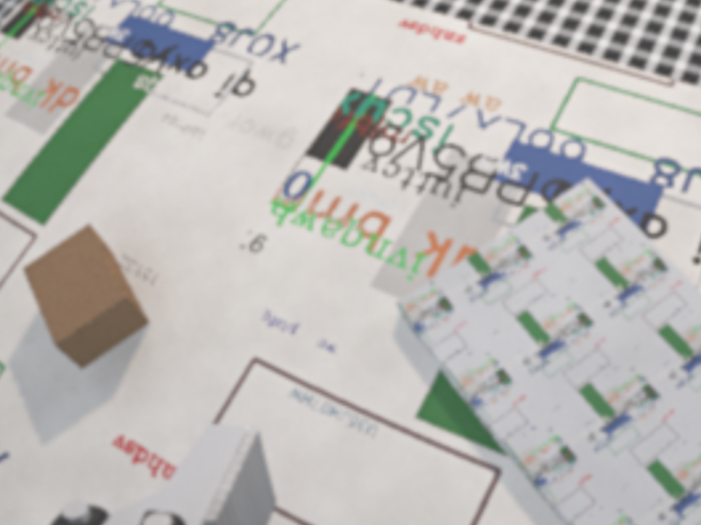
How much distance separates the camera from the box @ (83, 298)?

Roughly 0.525 metres

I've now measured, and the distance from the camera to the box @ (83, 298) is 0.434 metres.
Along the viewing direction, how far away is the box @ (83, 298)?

0.434 metres

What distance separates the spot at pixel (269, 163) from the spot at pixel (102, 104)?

Roughly 0.141 metres

